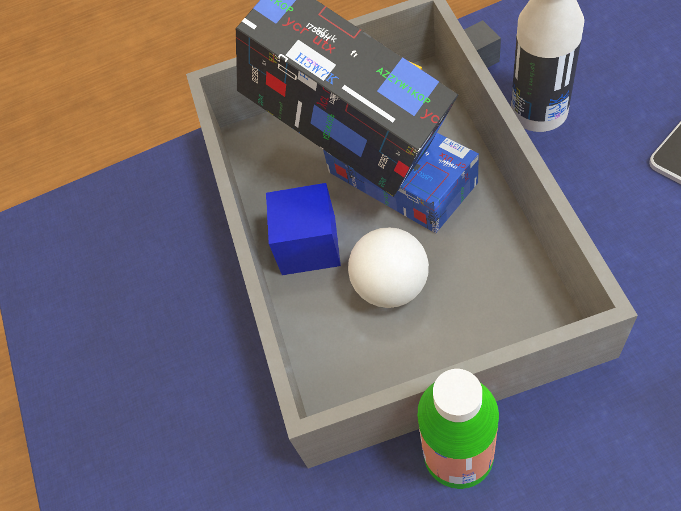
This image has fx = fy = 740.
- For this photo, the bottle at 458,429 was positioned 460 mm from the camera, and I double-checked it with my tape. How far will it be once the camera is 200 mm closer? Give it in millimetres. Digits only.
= 260
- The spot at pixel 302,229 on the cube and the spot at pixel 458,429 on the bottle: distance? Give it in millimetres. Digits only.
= 230
